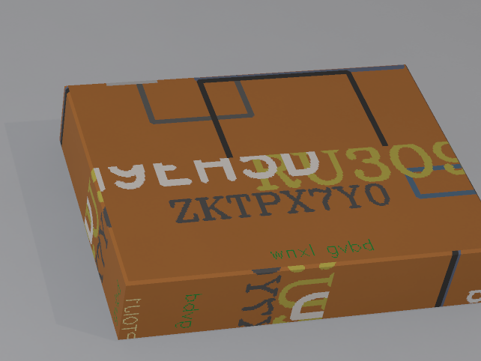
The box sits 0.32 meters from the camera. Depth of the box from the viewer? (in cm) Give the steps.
Depth ≈ 32.0 cm (your figure)
Answer: 32.0 cm
